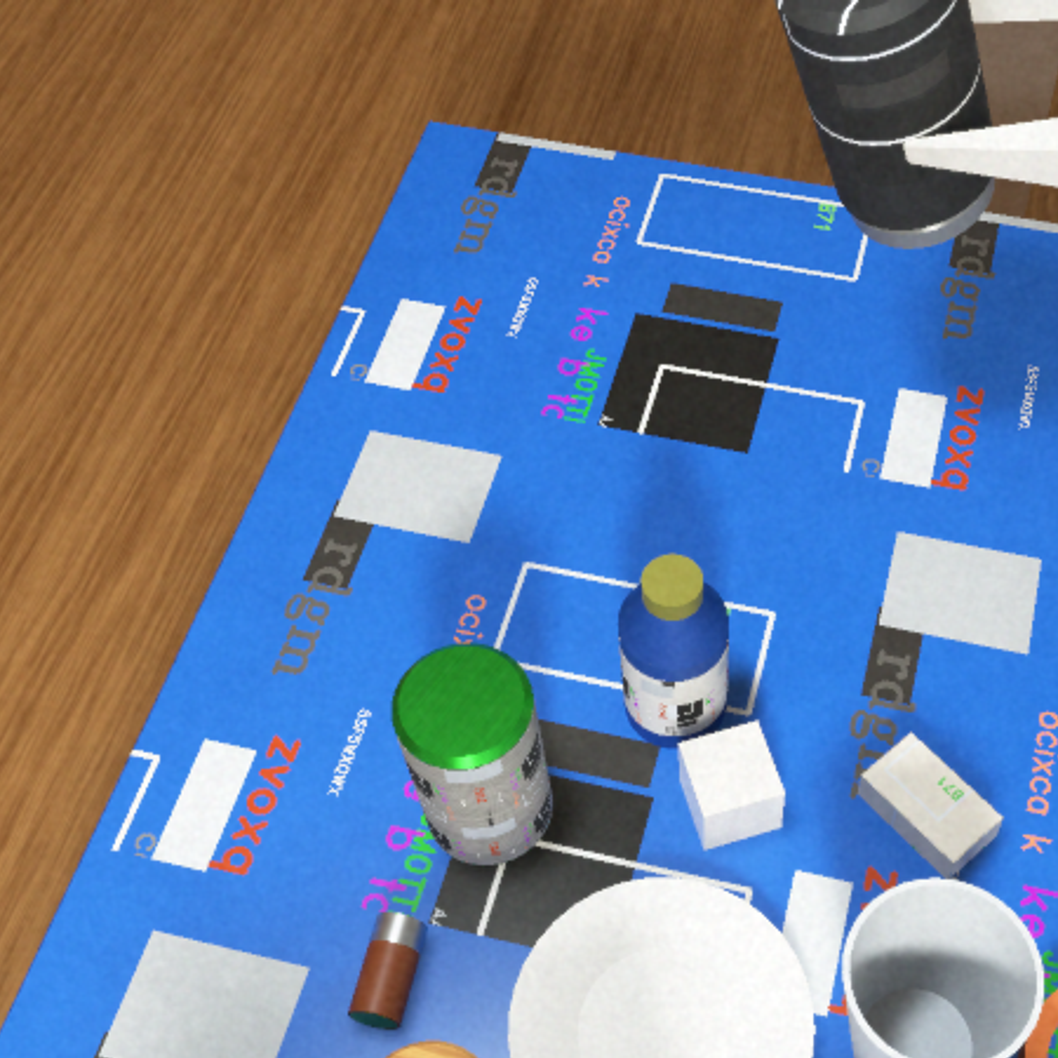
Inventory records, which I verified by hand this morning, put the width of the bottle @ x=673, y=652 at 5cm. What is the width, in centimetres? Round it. 5cm
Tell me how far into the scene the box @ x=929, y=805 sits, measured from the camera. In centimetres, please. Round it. 78cm
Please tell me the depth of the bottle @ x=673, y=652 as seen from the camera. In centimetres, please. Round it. 75cm
